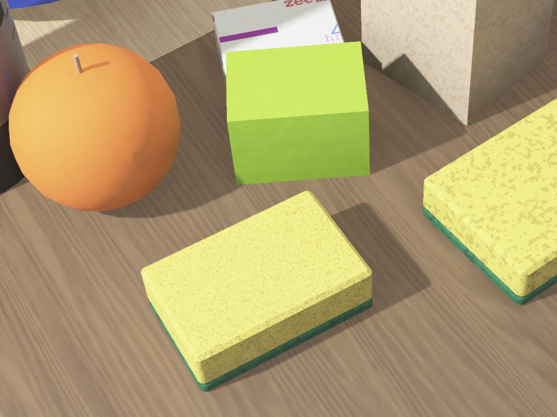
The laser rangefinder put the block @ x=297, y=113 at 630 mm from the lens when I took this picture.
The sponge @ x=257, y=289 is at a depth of 587 mm.
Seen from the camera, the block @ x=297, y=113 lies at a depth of 630 mm.
